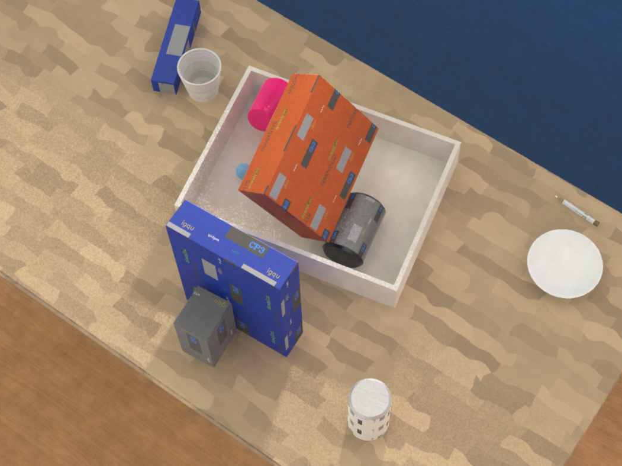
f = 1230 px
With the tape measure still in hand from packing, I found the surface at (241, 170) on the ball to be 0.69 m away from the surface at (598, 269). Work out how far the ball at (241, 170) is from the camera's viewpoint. approximately 2.33 m
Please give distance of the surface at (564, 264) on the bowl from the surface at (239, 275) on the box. approximately 0.66 m
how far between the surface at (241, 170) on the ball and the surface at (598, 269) 0.69 m
